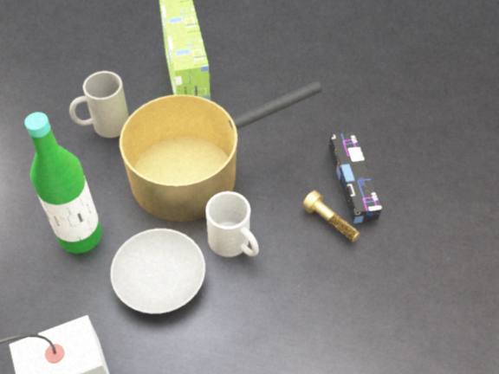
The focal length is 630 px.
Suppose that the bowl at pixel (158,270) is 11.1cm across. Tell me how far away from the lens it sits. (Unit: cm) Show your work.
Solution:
Real span = 11.1 cm, as given
Edge pixels: (111, 270), (204, 270)
Span in the image = 204 - 111 = 93 px
Distance from the camera = focal length · real span / span in the image = 630 · 11.1 / 93 = 75.2 cm
